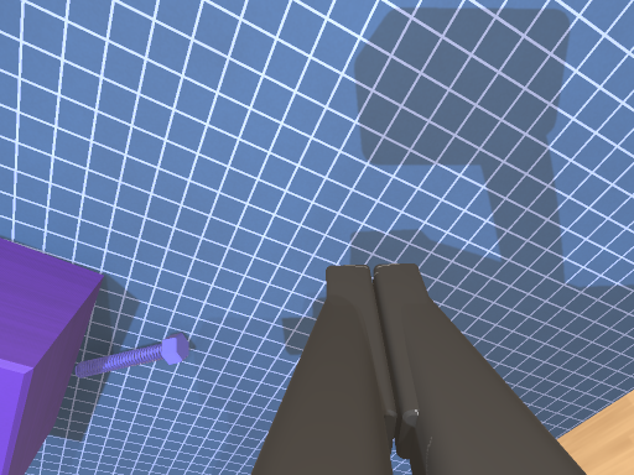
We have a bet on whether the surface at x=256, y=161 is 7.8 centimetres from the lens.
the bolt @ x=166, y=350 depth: 12.6 centimetres.
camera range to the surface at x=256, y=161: 9.8 centimetres.
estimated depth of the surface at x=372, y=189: 10.4 centimetres.
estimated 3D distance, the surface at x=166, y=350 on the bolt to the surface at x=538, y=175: 13.4 centimetres.
